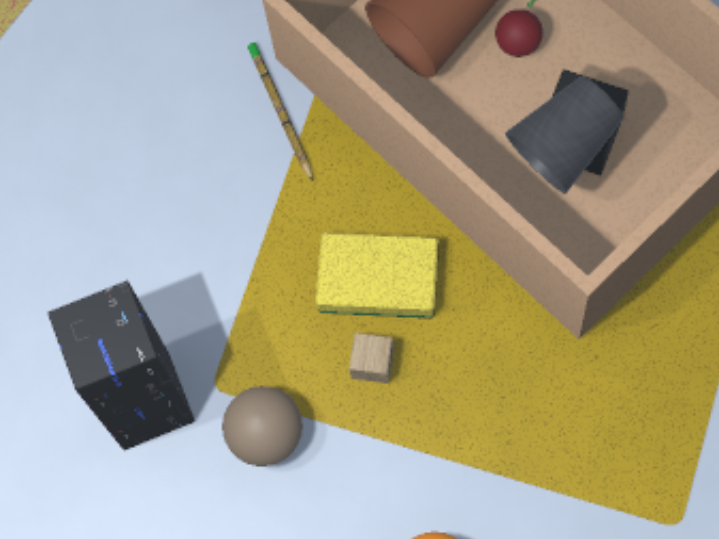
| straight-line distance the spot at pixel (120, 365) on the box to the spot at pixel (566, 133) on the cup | 42 cm. |
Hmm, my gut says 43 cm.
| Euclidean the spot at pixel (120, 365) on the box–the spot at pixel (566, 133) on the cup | 42 cm. |
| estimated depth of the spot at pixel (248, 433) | 142 cm. |
